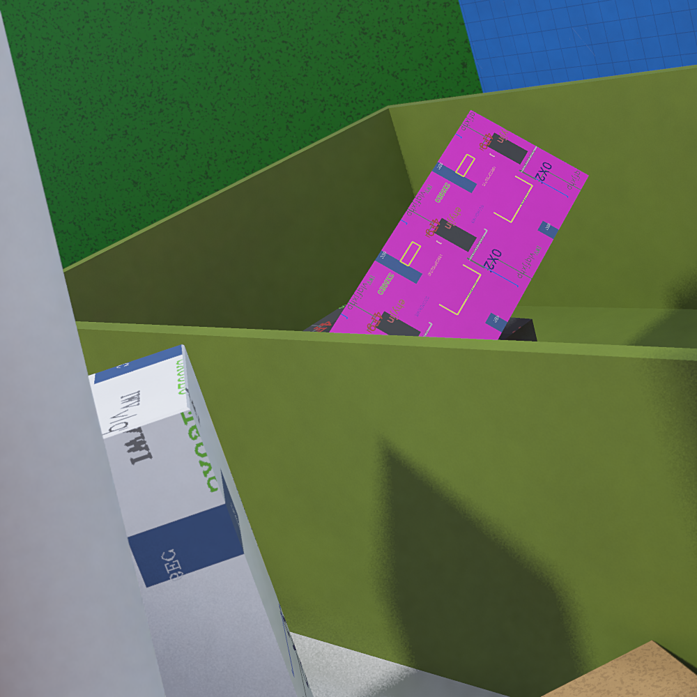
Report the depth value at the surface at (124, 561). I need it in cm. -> 30.4 centimeters
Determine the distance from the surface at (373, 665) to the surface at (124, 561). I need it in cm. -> 33.6 centimeters
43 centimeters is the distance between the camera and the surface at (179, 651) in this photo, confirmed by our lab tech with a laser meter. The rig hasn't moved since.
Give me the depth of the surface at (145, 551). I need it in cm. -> 41.7 centimeters
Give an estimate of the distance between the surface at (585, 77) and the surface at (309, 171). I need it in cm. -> 49.5 centimeters
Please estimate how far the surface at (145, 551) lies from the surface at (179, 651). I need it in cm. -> 3.8 centimeters
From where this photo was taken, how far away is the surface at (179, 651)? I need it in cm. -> 43 centimeters
